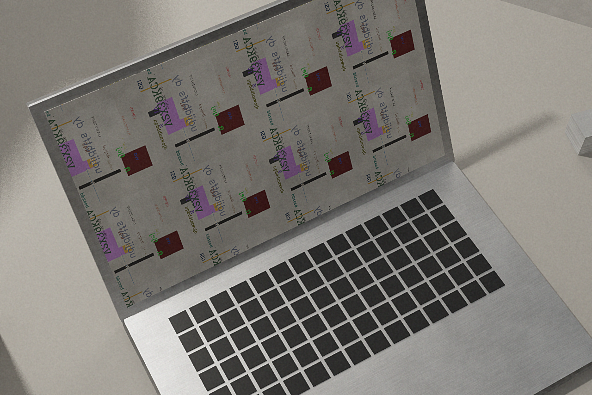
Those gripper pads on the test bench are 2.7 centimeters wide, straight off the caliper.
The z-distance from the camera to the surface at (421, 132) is 87.5 centimeters.
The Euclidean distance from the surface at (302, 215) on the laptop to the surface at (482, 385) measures 20.8 centimeters.
